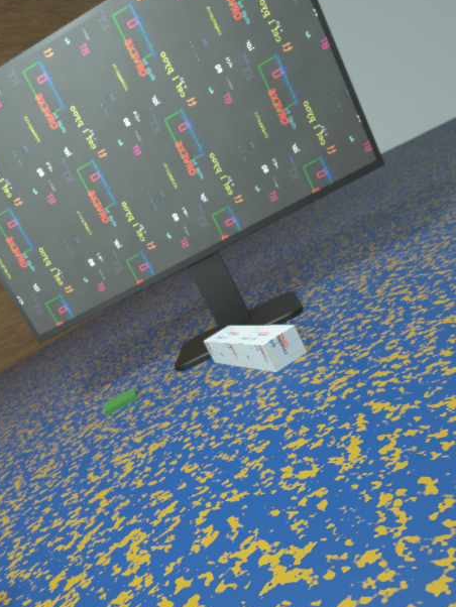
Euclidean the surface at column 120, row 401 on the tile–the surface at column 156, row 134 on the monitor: 404 millimetres.
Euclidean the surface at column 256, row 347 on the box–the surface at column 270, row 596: 358 millimetres.
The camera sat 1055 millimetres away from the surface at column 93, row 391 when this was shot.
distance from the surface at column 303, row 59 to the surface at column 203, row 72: 151 millimetres.
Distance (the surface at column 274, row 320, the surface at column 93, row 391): 435 millimetres.
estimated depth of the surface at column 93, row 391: 1055 millimetres.
